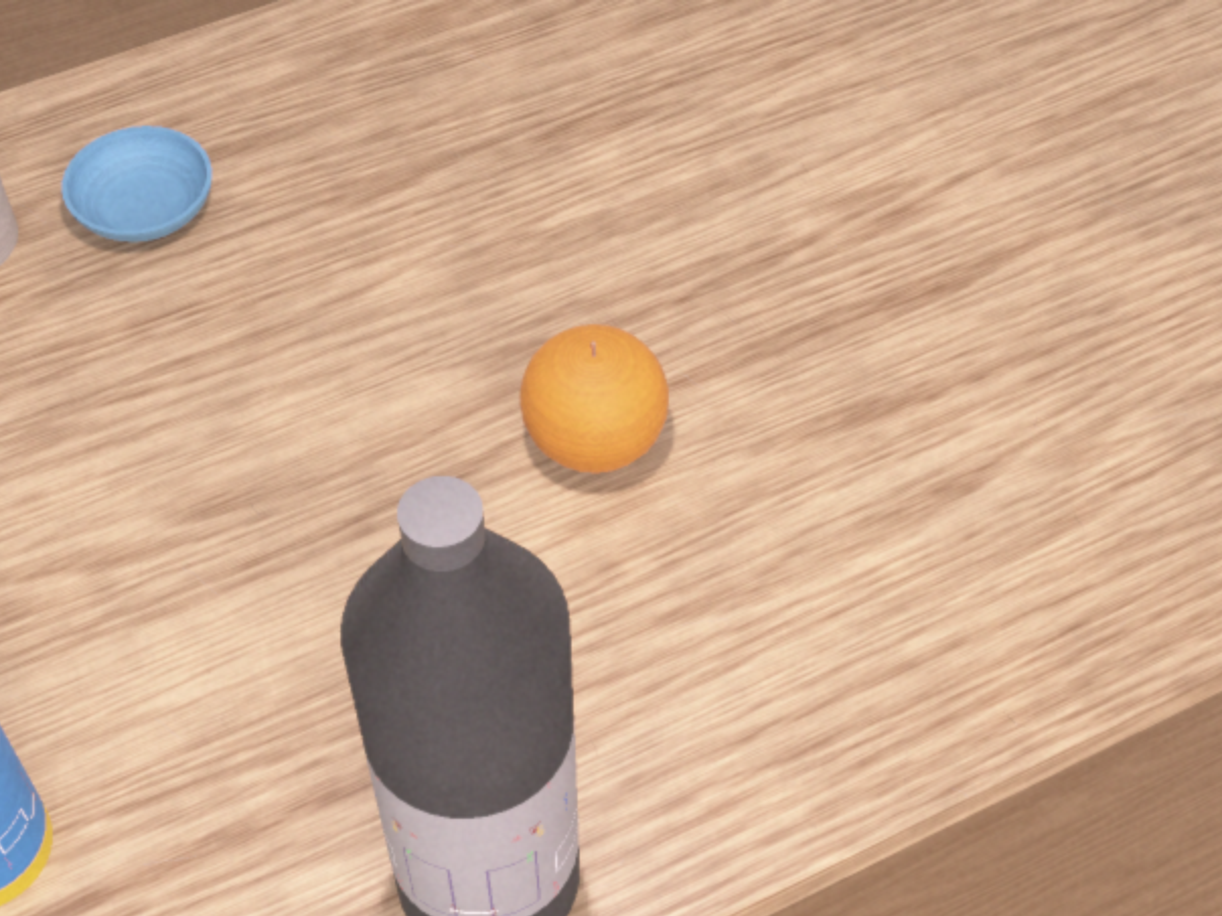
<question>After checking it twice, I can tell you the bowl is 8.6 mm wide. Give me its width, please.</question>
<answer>8.6 mm can't be right. It looks like about 8.6 cm.</answer>
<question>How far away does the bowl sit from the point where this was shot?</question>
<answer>approx. 118.7 cm</answer>
